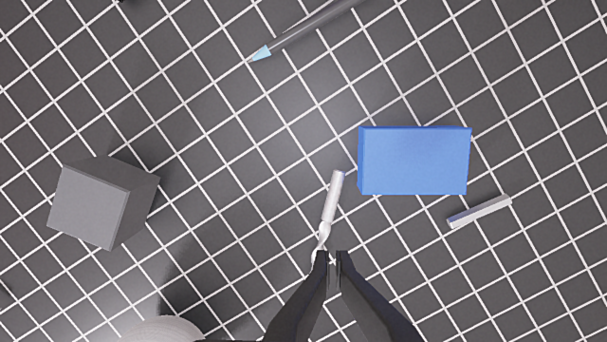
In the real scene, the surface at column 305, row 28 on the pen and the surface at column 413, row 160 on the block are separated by 103 mm, point to point.
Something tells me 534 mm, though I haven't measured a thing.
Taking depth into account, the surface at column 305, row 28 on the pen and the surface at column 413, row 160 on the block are 103 mm apart.
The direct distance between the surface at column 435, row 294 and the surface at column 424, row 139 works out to 120 mm.
